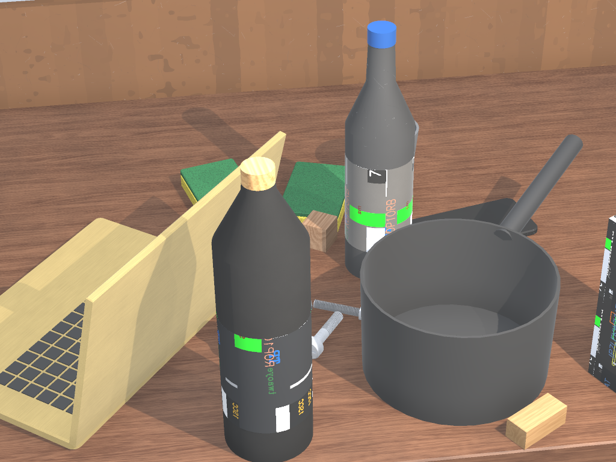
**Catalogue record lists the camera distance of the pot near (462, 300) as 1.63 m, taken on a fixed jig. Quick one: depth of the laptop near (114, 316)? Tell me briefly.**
1.36 m from the camera.

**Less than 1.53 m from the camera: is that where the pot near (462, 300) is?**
No

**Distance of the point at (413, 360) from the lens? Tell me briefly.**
1.43 m.

